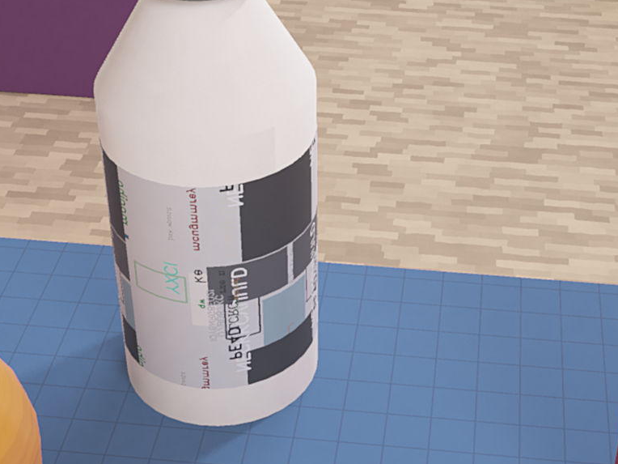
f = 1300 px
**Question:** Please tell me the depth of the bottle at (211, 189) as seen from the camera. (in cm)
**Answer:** 33.8

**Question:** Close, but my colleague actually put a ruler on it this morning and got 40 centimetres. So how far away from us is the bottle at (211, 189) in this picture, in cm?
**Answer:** 40

